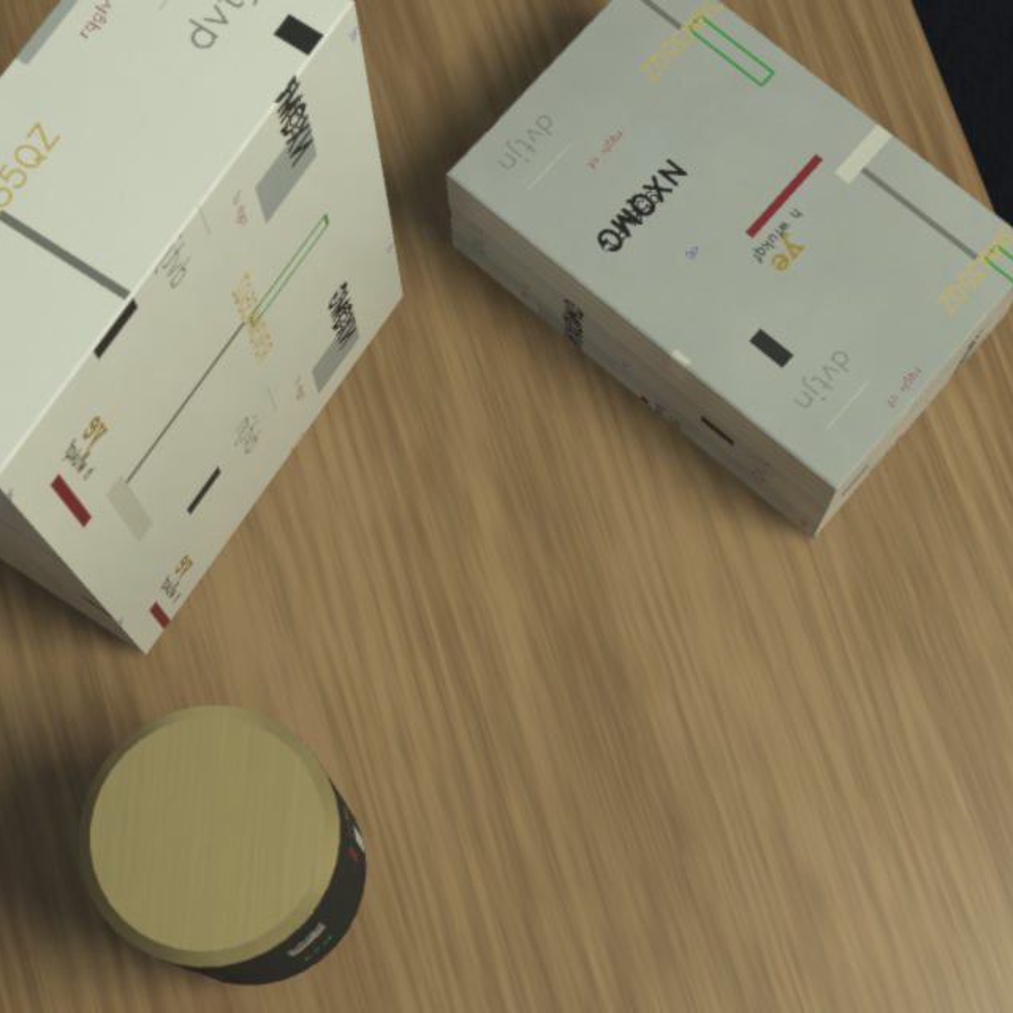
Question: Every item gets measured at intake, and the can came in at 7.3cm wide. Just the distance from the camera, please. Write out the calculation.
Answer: Actual span ~ 7.3 cm (as stated)
Edge pixels: (179, 966), (271, 720)
Apparent span = sqrt((271 - 179)**2 + (966 - 720)**2) = 263 px
Focal length ~ 2210 px
Depth = focal length * actual span / apparent span = 2210 * 7.3 / 263 = 61.3 cm
